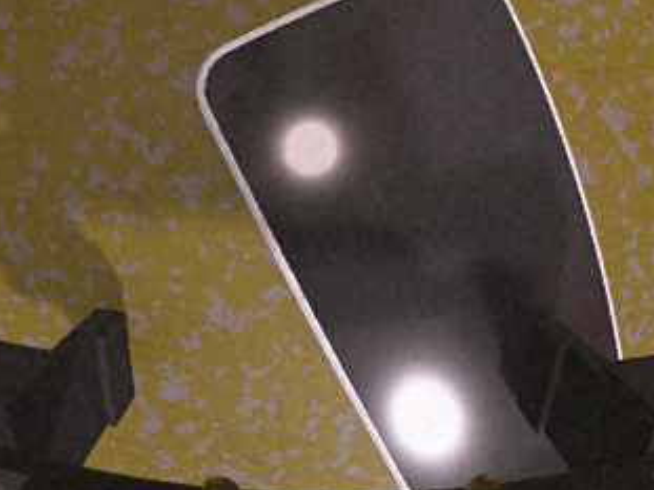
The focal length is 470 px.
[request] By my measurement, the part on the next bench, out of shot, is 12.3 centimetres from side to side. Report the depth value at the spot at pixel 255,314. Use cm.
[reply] 11.3 centimetres.
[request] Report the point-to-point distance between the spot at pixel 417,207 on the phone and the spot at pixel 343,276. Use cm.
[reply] 2.2 centimetres.
